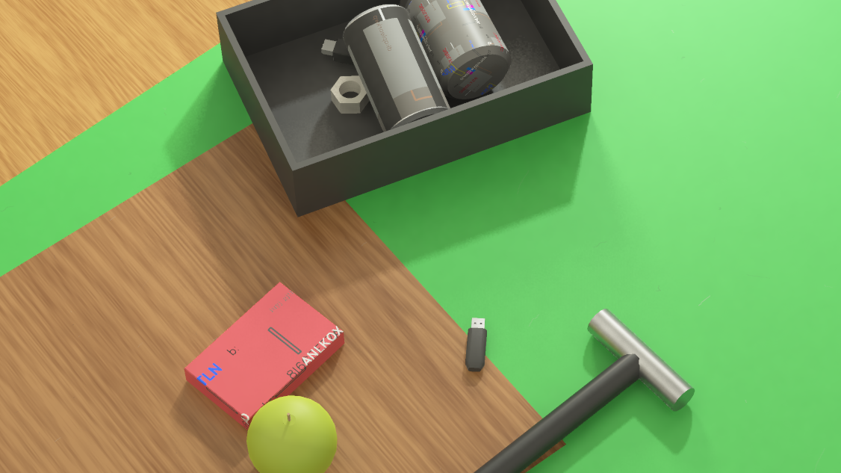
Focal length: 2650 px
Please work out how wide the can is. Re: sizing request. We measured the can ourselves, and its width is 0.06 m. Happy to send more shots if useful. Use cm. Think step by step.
Real span = 6.0 cm (from the question)
No estimate is needed, so the answer is 6.0 cm.
